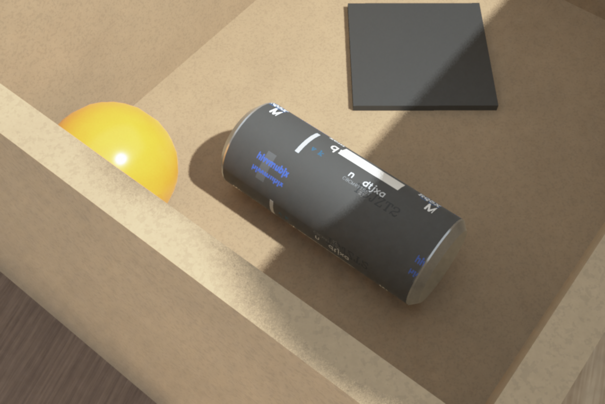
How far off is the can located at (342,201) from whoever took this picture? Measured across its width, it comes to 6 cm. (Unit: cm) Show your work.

Physical size = 6.0 cm, as given
Endpoints: (313, 240), (366, 160)
Size in pixels = sqrt((366 - 313)**2 + (240 - 160)**2) = 96 px
Focal length ~ 750 px
Distance = focal length * physical size / size in pixels = 750 * 6.0 / 96 = 46.9 cm
